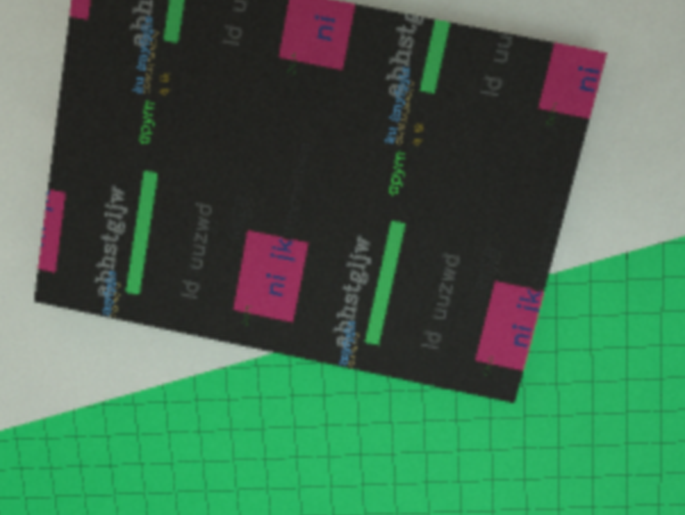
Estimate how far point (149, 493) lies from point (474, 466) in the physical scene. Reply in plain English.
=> Estimated: 6.3 inches.
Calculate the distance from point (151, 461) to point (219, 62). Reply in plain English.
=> roughly 7.5 inches
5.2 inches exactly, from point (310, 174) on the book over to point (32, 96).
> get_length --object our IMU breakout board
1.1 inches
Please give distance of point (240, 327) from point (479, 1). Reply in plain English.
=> I get 6.8 inches.
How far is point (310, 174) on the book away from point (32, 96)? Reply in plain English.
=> I get 5.2 inches.
